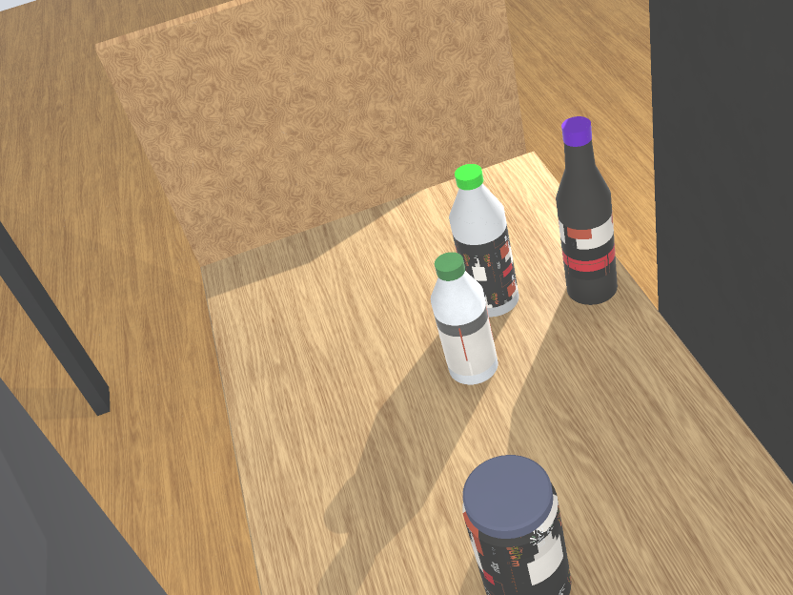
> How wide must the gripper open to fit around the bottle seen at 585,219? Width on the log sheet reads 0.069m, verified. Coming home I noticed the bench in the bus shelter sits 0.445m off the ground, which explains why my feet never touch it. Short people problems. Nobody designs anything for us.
0.069m
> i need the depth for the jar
0.833m
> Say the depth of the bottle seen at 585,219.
1.174m
